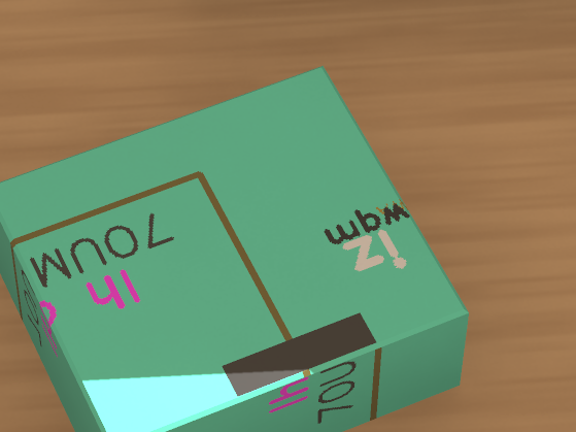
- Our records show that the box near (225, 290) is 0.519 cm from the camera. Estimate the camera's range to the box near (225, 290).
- I think there's been a mix-up: it looks like 0.519 metres, not 0.519 cm.
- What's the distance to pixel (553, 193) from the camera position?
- 0.57 metres
